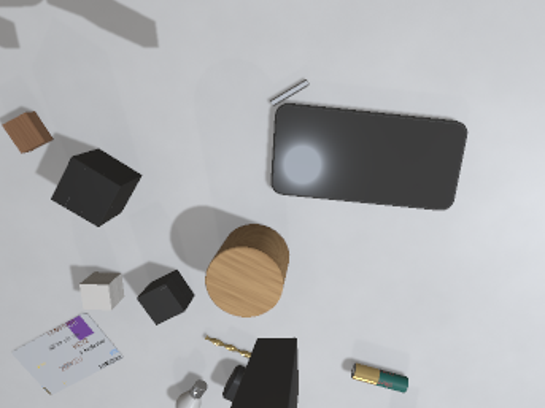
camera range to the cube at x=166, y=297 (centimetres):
34.9
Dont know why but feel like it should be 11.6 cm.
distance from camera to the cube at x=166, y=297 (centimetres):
34.9
